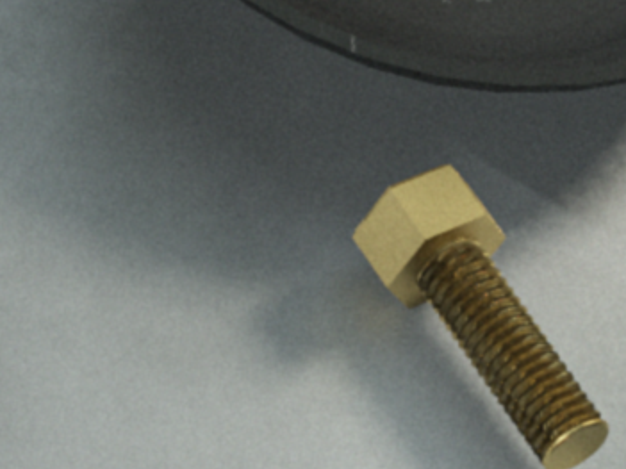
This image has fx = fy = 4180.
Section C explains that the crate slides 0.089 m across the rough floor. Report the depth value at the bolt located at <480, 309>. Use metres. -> 0.629 m.
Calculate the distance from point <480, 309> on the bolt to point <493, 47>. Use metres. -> 0.058 m.
